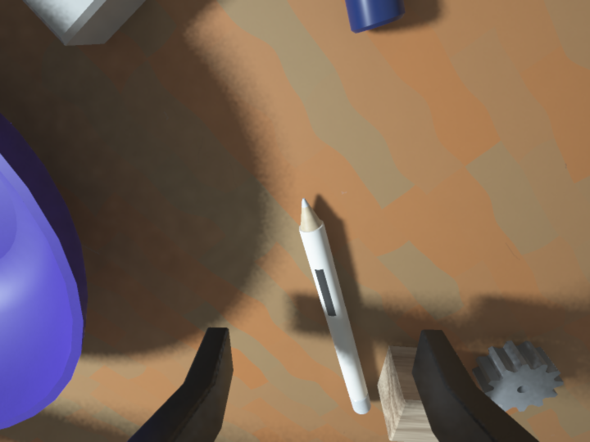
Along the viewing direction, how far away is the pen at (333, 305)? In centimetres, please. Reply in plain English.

Close to 14.3 centimeters.

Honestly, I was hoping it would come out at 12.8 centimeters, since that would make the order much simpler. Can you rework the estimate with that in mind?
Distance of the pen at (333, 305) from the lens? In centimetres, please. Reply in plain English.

Depth: 14.3 centimeters.

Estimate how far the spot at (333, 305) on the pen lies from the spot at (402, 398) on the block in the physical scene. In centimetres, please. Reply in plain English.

4.8 centimeters

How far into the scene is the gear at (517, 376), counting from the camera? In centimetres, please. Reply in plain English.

15.6 centimeters.

